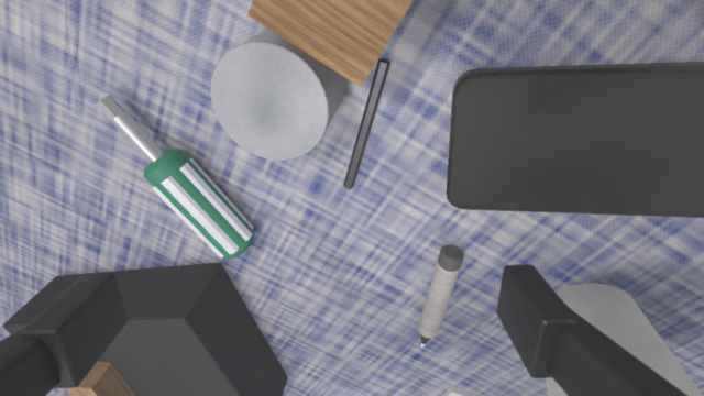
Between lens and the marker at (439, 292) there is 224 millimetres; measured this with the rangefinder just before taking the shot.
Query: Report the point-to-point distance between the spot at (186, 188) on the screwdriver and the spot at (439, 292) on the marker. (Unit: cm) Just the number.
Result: 15.2
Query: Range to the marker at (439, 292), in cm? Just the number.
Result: 22.4
